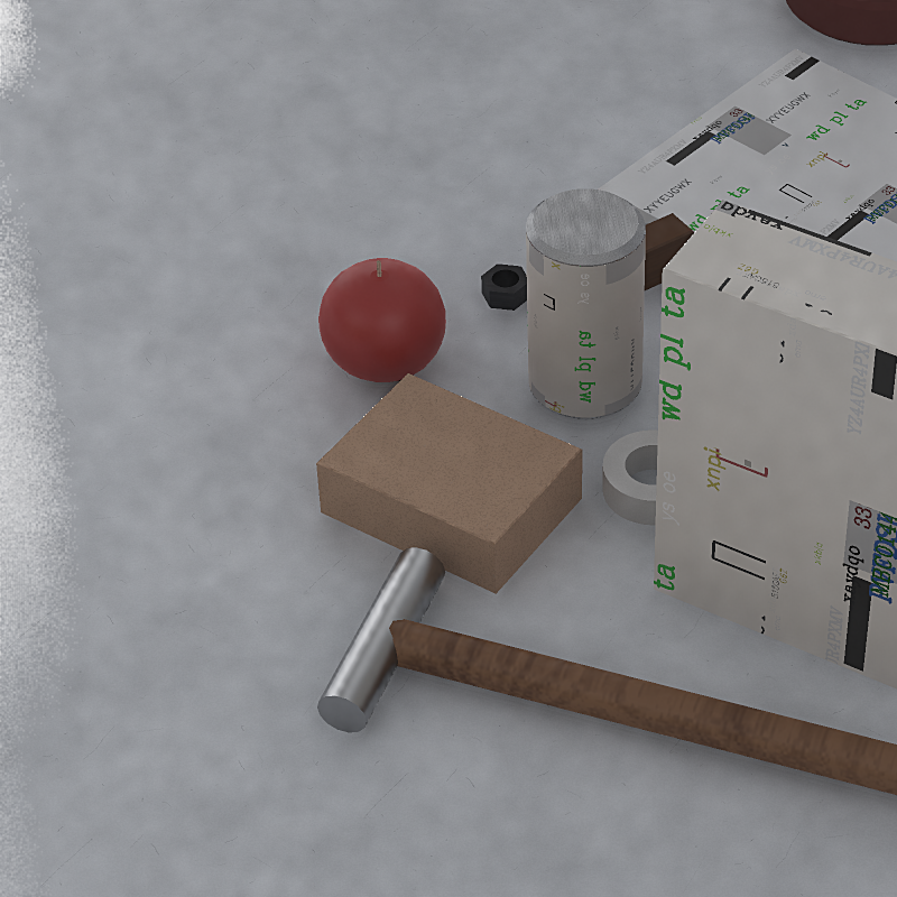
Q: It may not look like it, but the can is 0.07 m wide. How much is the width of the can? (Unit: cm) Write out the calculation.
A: Physical size = 7.0 cm (from the question)
So the width is 7.0 cm.
